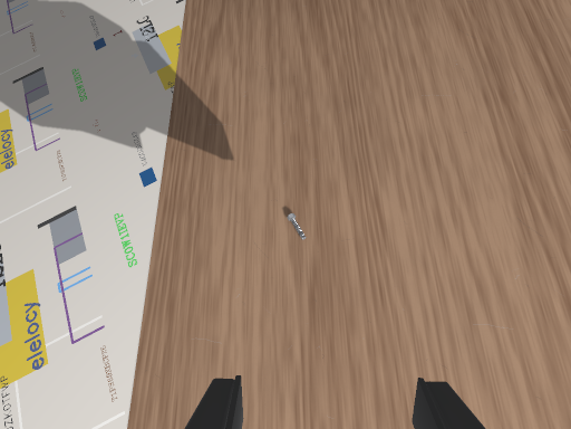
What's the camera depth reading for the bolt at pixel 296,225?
That's 248 millimetres.
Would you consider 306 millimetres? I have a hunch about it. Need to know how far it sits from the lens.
Estimated at 248 millimetres.
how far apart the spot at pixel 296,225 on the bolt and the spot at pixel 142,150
I get 143 millimetres.
